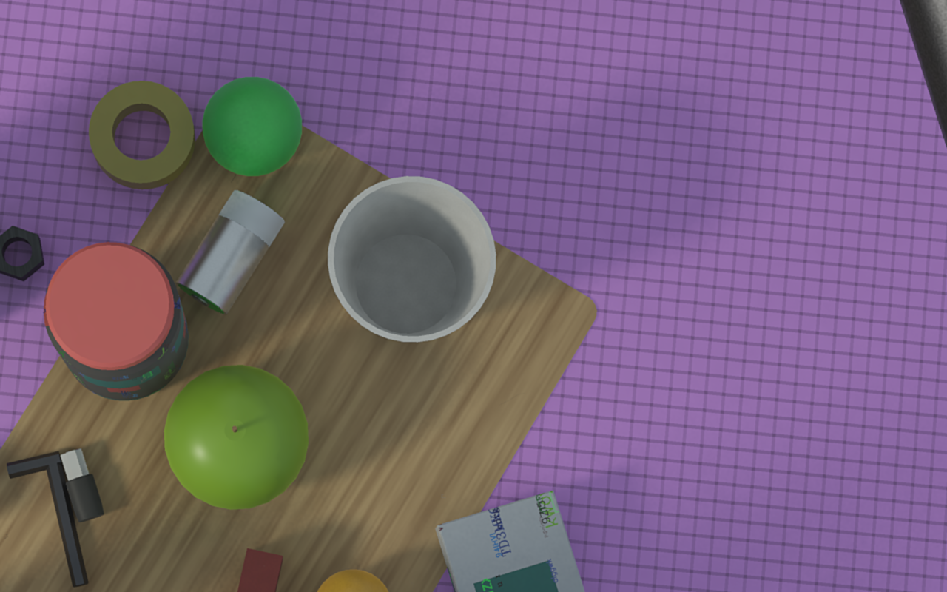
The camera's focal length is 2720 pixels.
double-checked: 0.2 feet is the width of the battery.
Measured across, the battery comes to 0.2 feet.
